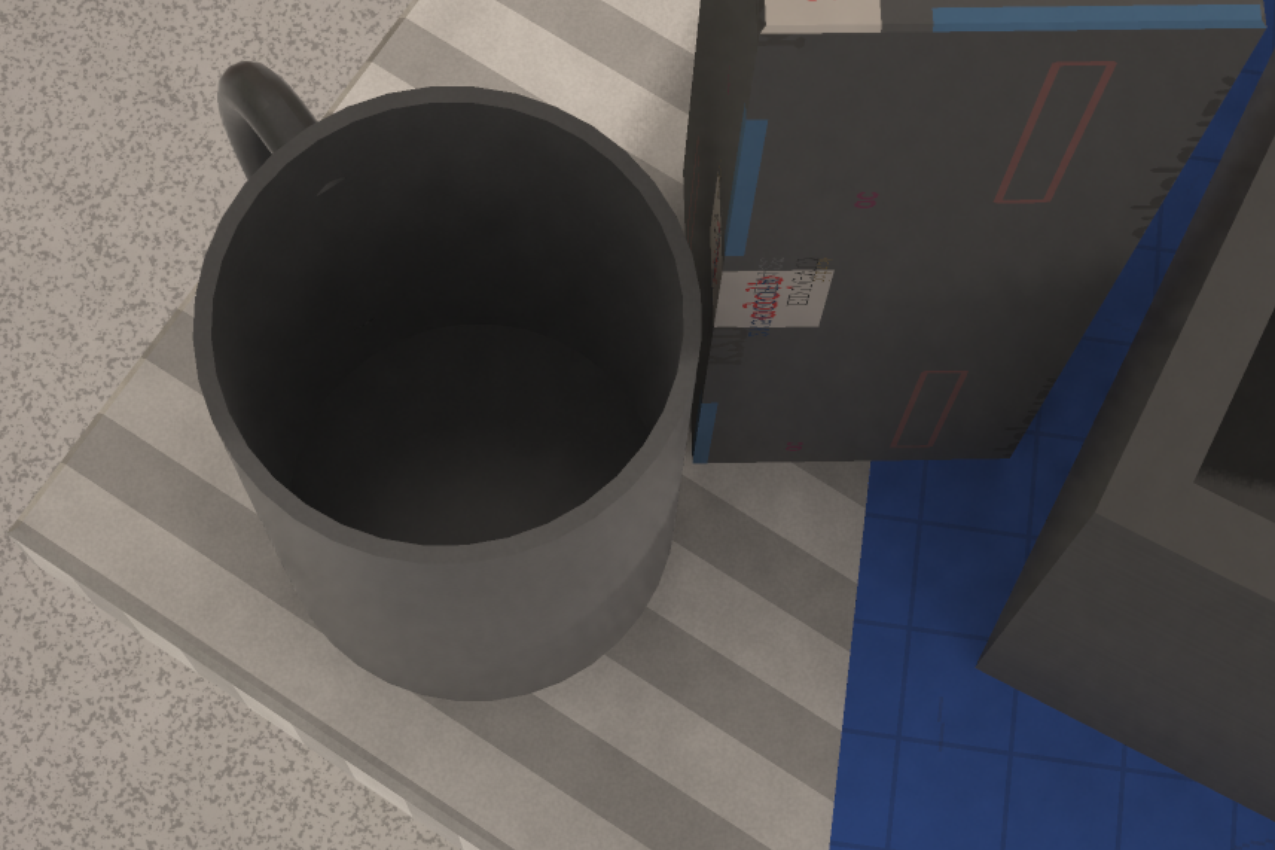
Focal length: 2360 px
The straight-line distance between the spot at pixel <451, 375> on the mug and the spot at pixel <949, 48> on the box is 20.6 cm.
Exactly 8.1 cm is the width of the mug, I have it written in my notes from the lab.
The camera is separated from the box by 31.7 cm.
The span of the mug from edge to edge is 8.1 cm.
